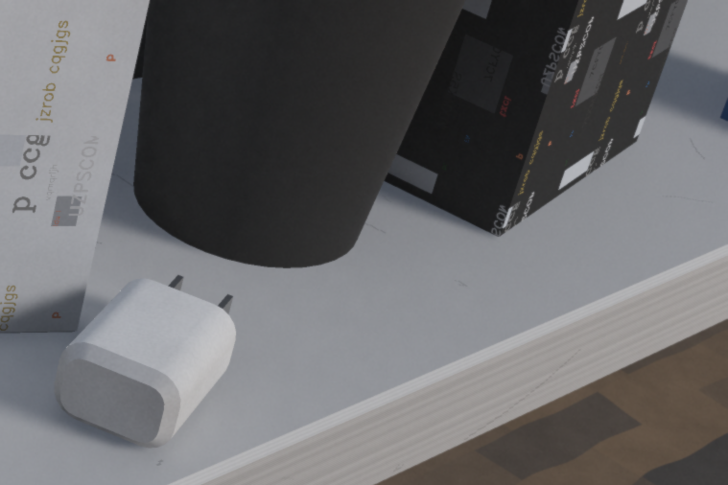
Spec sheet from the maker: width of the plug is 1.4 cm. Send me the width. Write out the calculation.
True size = 1.4 cm (from the question)
No estimate is needed, so the answer is 1.4 cm.
